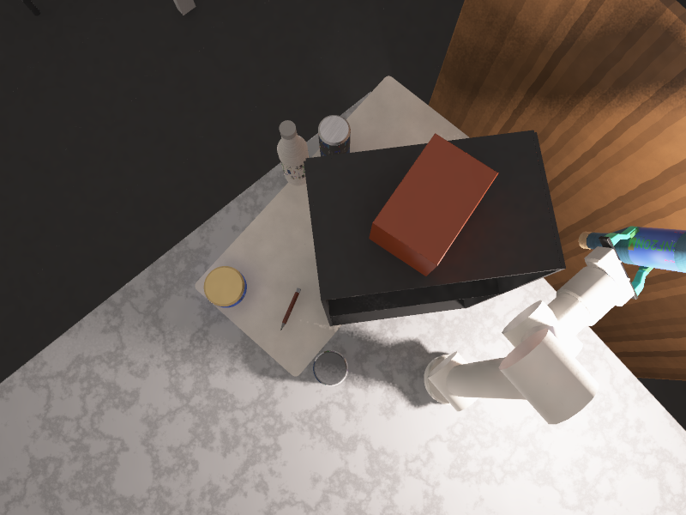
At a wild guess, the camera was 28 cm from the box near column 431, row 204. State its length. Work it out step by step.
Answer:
Depth ≈ 58.2 cm
Opposite edges: (397, 256), (465, 153)
Size in pixels = √((465 − 397)² + (256 − 153)²) = 123 px
Focal length ≈ 520 px
Physical size = depth × size in pixels ÷ focal length = 58.2 × 123 ÷ 520 = 13.8 cm
